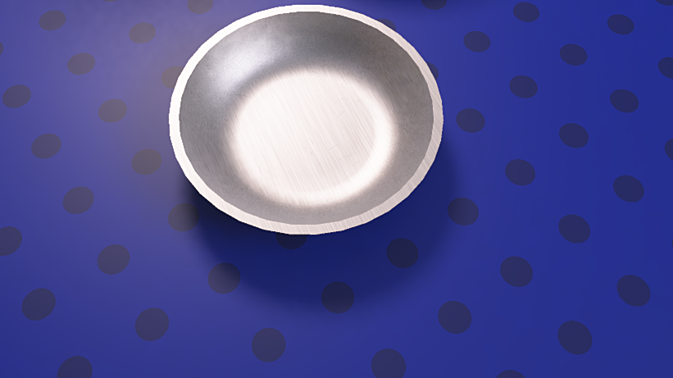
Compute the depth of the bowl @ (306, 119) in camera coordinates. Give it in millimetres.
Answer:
282 millimeters.
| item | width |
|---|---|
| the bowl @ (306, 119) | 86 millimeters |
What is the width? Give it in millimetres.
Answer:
86 millimeters.
